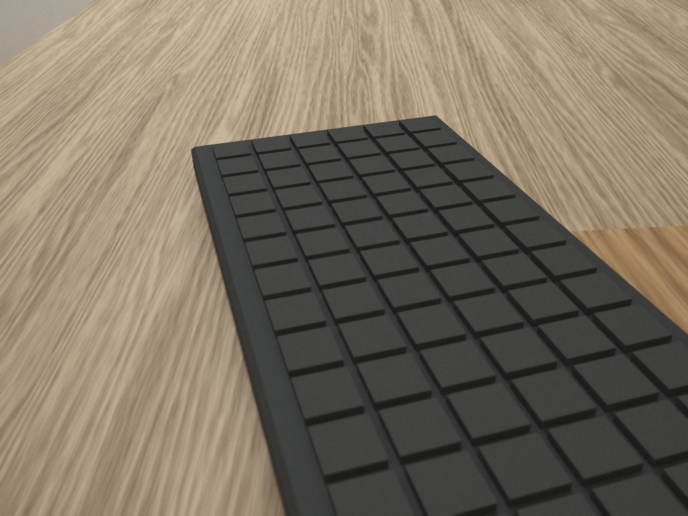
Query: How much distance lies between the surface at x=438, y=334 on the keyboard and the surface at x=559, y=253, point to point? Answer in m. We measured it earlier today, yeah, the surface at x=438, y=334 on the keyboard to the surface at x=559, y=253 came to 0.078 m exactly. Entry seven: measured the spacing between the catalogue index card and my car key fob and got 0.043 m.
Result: 0.078 m
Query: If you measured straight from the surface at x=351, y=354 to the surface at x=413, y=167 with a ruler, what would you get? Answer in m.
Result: 0.155 m
